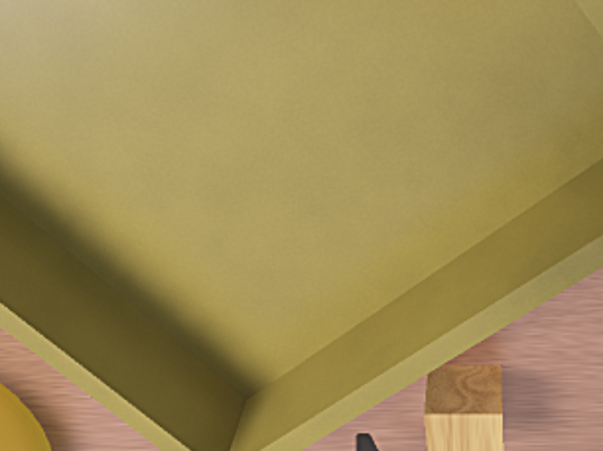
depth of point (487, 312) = 0.21 m.
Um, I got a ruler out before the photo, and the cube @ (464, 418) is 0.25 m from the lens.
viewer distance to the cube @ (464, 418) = 0.25 m.
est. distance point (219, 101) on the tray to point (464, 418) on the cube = 0.12 m.
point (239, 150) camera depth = 0.24 m.
